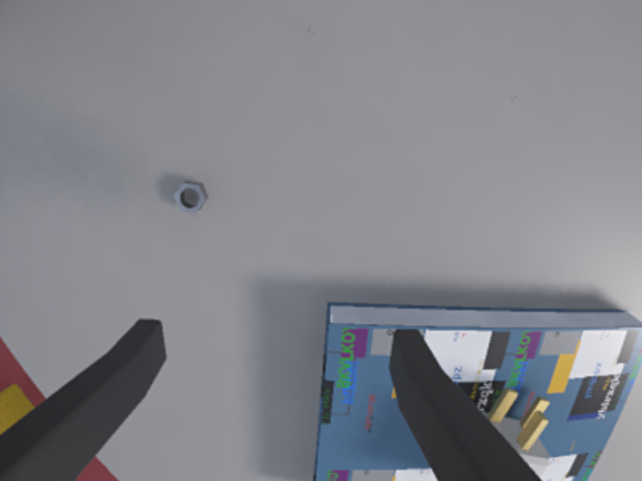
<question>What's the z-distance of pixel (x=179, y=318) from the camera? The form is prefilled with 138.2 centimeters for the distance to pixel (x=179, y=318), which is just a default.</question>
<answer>Roughly 20.5 centimeters from the viewpoint.</answer>
